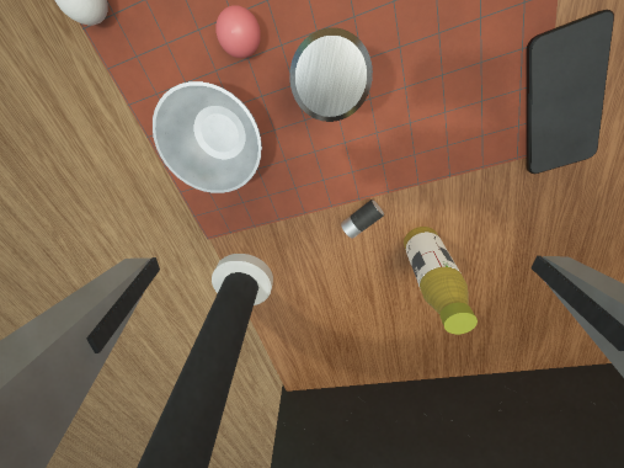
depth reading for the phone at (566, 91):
289 mm
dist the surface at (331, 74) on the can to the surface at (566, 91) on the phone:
266 mm
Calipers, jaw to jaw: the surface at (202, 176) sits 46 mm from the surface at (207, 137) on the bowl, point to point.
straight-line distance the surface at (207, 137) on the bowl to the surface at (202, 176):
46 mm
